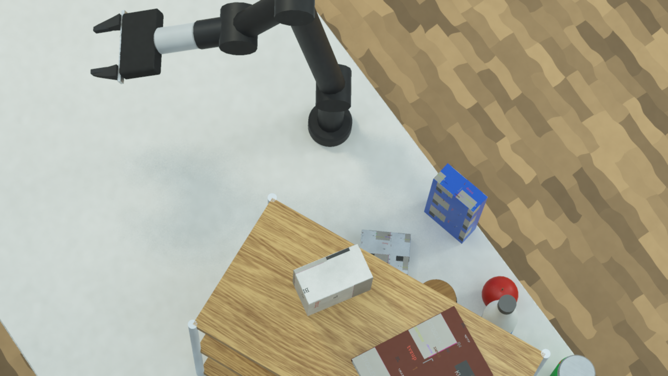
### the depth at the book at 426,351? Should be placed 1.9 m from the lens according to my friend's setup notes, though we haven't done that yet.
around 2.8 m

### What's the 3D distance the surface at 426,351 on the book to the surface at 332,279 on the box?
around 0.2 m

